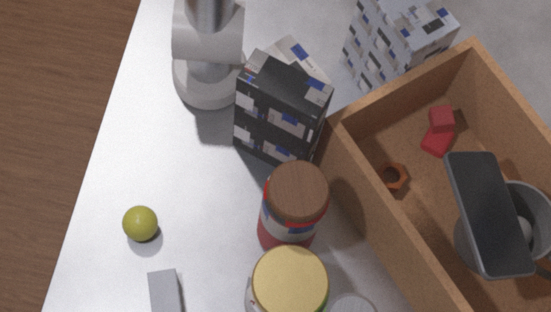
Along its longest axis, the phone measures 0.141 m.
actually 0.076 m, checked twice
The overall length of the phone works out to 0.076 m.
